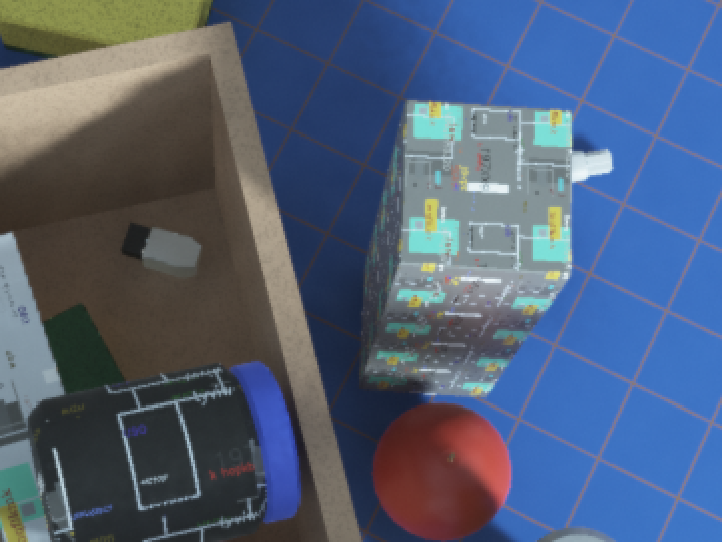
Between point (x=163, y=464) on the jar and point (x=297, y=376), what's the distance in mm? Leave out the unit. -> 76
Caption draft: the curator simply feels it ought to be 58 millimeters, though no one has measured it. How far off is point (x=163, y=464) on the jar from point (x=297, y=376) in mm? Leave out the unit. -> 76
